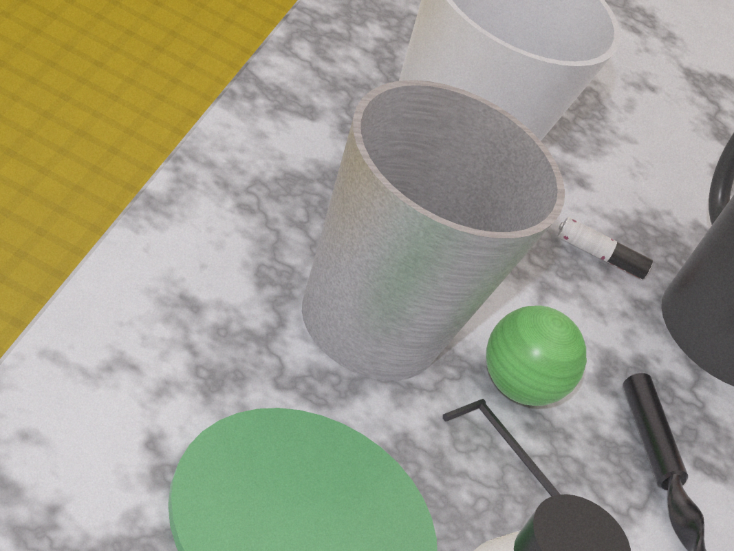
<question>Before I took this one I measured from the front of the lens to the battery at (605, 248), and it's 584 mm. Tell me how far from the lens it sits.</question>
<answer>584 mm</answer>
